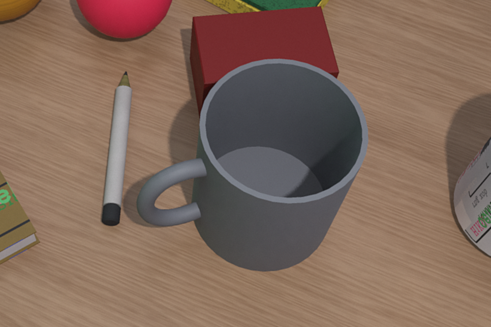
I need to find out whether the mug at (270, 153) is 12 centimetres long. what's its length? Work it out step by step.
Depth ~ 42.7 cm
Opposite edges: (213, 251), (308, 64)
Size in the image = sqrt((308 - 213)**2 + (251 - 64)**2) = 210 px
Focal length ~ 750 px
Actual size = depth * size in the image / focal length = 42.7 * 210 / 750 = 12.0 cm
